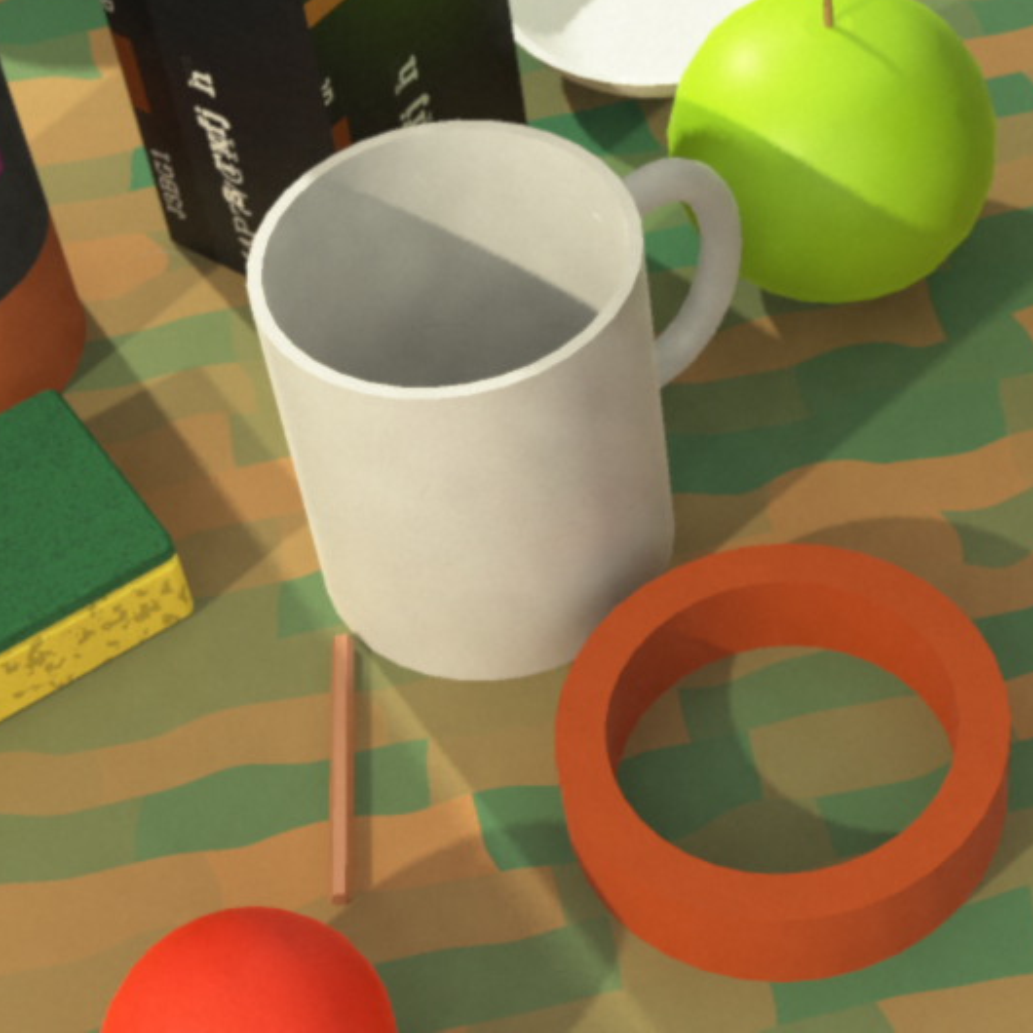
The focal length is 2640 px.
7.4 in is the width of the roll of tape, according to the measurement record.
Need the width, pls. 7.4 in
